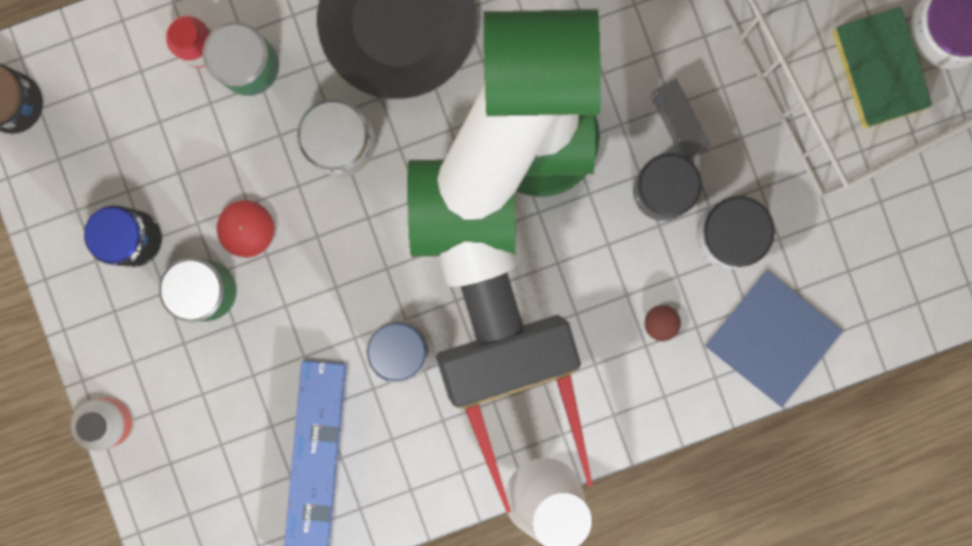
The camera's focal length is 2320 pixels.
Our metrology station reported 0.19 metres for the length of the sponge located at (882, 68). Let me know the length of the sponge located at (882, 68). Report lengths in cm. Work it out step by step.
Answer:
Real size = 19.0 cm (as stated)
There's nothing to calculate: the length is 19.0 cm.
